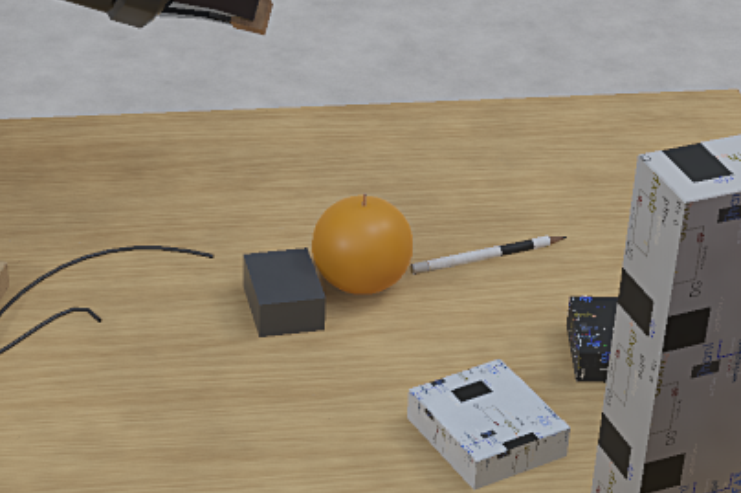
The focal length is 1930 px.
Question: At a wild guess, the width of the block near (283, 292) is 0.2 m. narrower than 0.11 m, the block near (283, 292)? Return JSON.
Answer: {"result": true}

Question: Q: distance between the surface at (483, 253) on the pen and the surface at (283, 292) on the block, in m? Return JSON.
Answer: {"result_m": 0.18}

